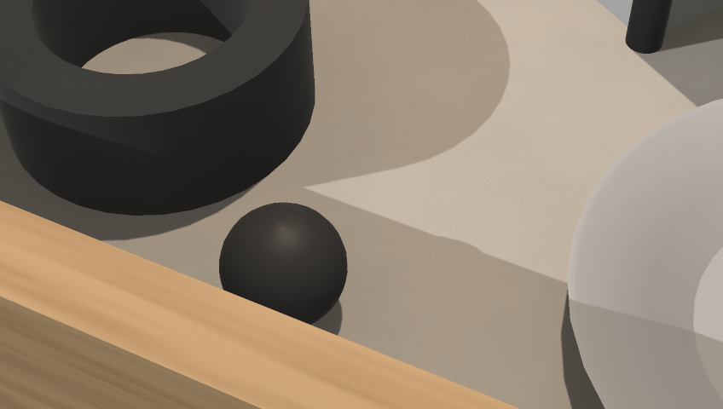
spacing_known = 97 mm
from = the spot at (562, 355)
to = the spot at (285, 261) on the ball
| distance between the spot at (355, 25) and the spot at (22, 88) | 151 mm |
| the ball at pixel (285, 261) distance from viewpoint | 368 mm |
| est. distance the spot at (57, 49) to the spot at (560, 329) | 221 mm |
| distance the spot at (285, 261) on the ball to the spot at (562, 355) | 97 mm |
